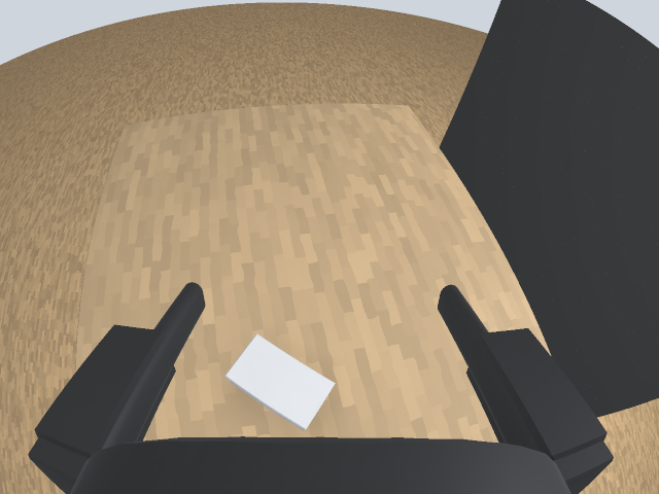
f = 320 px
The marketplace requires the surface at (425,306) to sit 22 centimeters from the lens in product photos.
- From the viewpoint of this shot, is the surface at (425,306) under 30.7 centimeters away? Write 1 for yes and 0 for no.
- 0
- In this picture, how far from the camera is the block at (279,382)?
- 26.7 centimeters
